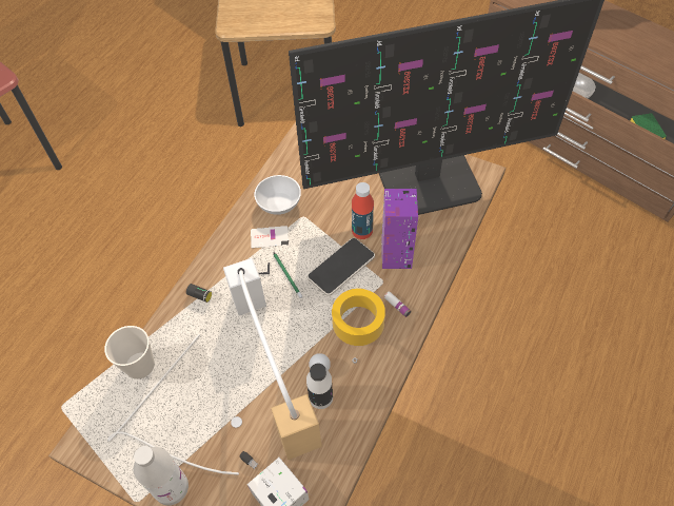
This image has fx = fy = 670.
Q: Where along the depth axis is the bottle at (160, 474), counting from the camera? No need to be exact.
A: About 1.1 m
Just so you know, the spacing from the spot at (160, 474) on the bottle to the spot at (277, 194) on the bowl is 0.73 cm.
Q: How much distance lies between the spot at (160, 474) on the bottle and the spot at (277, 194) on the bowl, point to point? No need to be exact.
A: I think there's been a mix-up: it looks like 0.73 m, not 0.73 cm.
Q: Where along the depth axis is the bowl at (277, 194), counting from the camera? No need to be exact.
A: About 1.61 m
